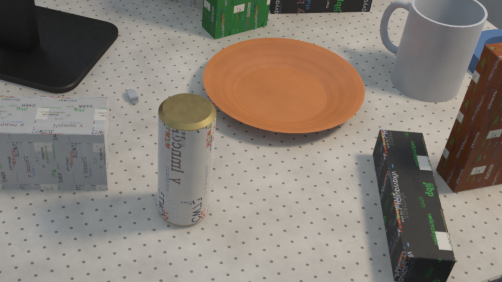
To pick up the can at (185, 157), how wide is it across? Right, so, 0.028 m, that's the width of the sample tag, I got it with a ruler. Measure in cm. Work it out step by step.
Depth ≈ 63.8 cm
Opposite edges: (158, 159), (212, 159)
Size in pixels = 212 - 158 = 54 px
Focal length ≈ 680 px
Physical size = depth × size in pixels / focal length = 63.8 × 54 / 680 = 5.1 cm
